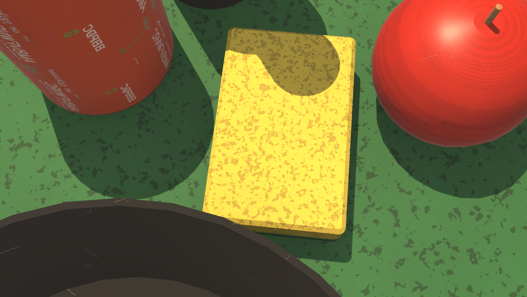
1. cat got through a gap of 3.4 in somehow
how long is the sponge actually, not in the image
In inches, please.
3.8 in
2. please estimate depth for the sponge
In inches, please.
9 in
